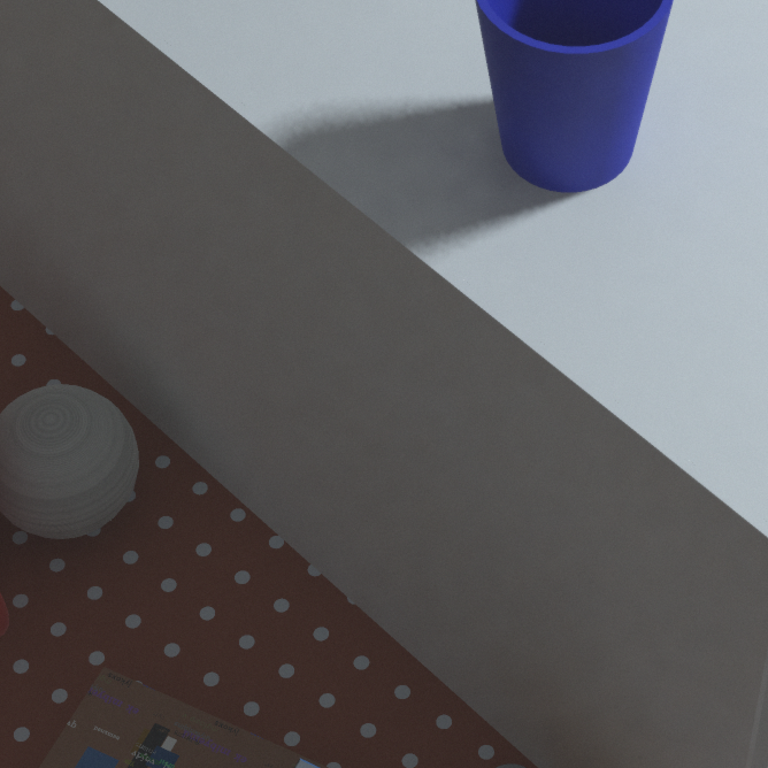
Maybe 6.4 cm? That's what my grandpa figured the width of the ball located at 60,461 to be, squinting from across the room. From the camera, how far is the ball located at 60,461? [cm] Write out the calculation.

True size ≈ 6.5 cm
Endpoints: (6, 516), (115, 406)
Apparent size = sqrt((115 - 6)^2 + (516 - 406)^2) = 155 px
Focal length ≈ 2510 px
Depth = focal length * true size / apparent size = 2510 * 6.5 / 155 = 105.3 cm
